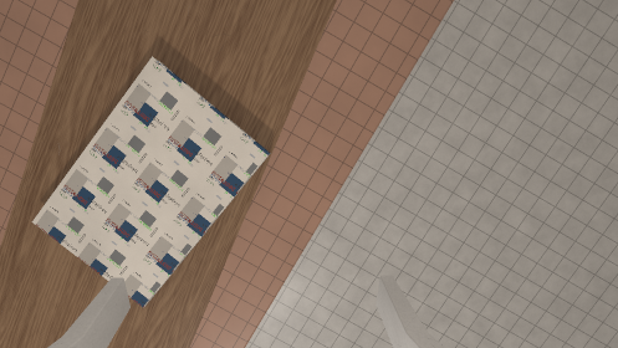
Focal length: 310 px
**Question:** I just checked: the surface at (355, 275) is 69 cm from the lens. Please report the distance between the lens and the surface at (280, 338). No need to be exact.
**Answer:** 69 cm

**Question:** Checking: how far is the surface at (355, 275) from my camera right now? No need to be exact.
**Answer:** 69 cm

